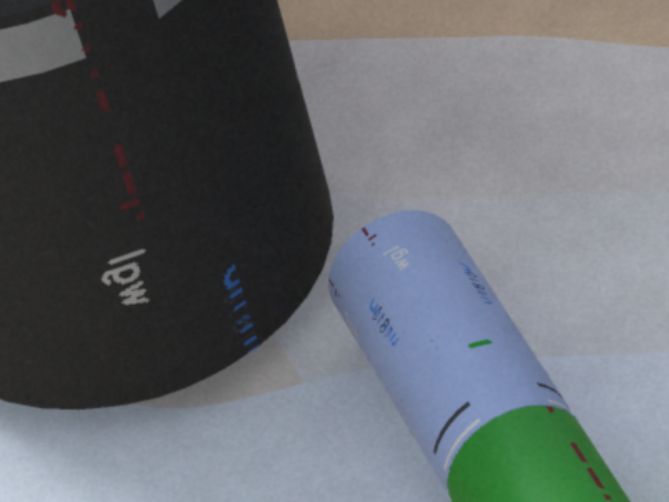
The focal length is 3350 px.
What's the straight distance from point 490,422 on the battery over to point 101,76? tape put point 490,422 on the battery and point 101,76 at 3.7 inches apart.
3.7 inches
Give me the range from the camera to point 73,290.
25.1 inches
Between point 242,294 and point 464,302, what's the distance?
1.8 inches
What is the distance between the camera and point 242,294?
25.8 inches
